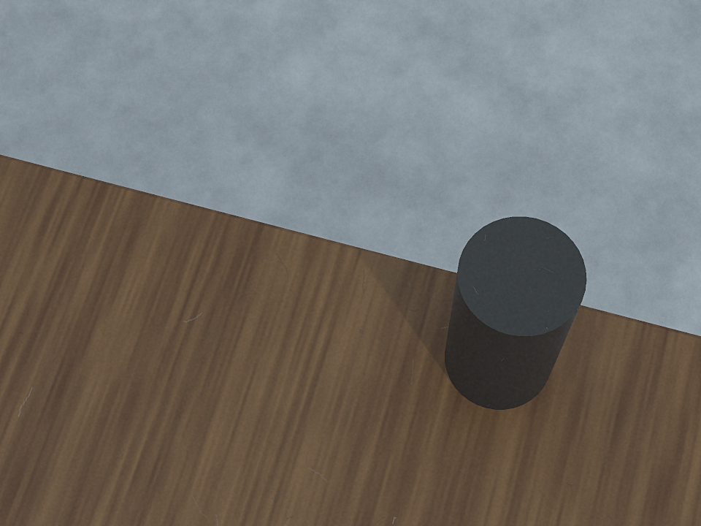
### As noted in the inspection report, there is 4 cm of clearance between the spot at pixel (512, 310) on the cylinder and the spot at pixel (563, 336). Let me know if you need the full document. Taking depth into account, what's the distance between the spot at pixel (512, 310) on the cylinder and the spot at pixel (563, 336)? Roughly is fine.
4 cm

